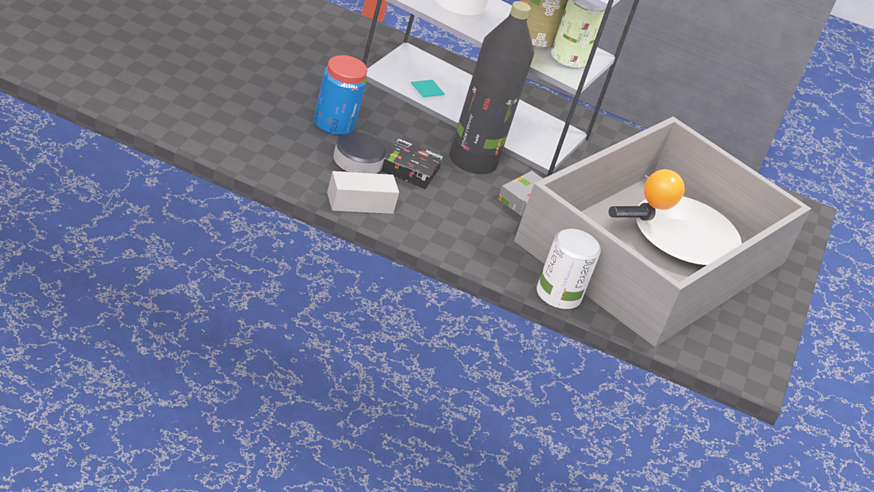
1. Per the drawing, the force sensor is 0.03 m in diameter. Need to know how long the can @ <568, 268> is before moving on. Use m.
0.13 m
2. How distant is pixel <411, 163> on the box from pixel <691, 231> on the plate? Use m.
0.5 m
